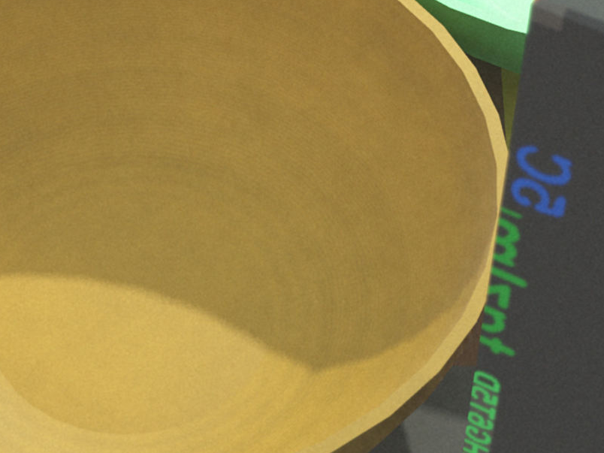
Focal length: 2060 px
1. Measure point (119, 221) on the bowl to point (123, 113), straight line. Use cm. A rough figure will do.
3 cm.
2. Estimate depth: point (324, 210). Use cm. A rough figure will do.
48 cm.
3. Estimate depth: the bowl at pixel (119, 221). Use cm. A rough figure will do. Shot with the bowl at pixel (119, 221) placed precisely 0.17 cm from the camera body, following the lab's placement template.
I think there's been a mix-up: it looks like 49 cm, not 0.17 cm.
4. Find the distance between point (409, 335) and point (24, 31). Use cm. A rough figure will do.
12 cm.
